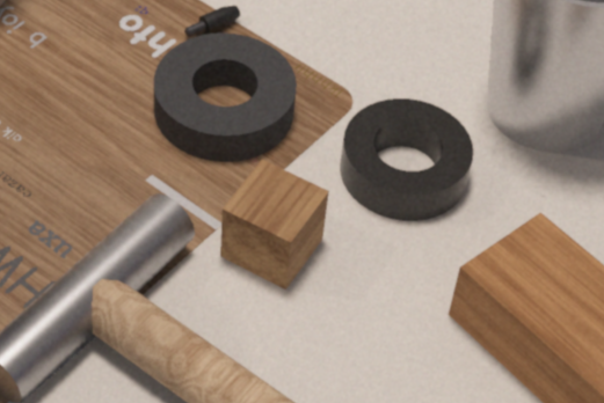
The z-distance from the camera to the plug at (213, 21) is 73.2 centimetres.
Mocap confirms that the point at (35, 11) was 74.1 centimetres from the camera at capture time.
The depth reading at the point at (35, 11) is 74.1 centimetres.
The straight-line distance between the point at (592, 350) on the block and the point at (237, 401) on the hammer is 14.2 centimetres.
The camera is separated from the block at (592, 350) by 58.6 centimetres.
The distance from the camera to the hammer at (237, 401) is 57.2 centimetres.
